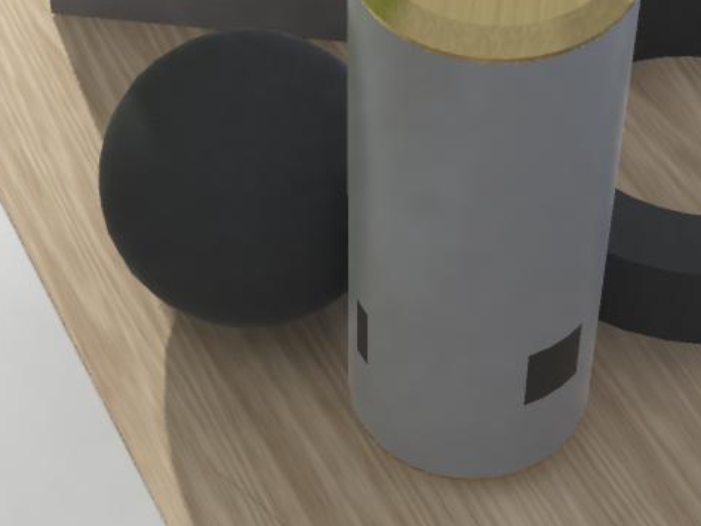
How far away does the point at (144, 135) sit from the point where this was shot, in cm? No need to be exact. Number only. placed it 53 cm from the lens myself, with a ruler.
53
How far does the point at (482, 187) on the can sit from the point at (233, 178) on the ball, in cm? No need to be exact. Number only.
8
